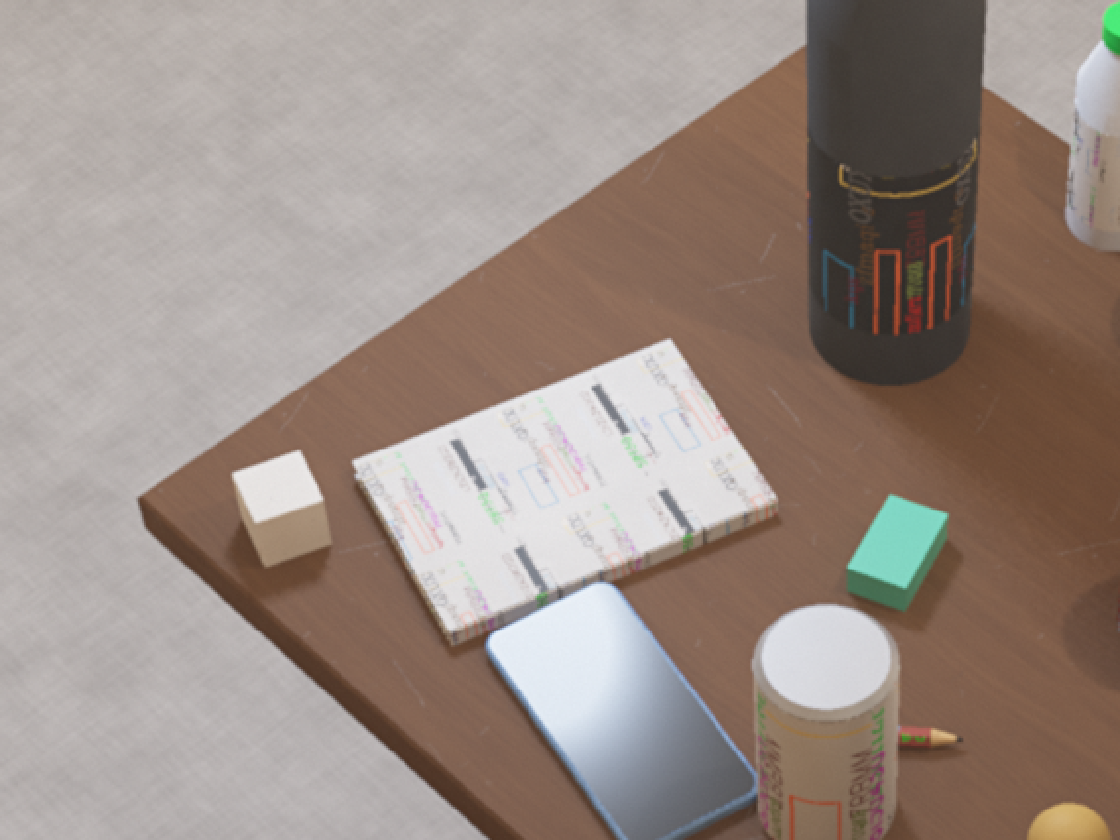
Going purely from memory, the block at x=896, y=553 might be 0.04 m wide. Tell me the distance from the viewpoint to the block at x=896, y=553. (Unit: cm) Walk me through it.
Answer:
True size ≈ 3.5 cm
Edges: (867, 536), (927, 569)
Apparent size = sqrt((927 - 867)^2 + (569 - 536)^2) = 68 px
Focal length ≈ 3210 px
Distance = focal length * true size / apparent size = 3210 * 3.5 / 68 = 165.2 cm
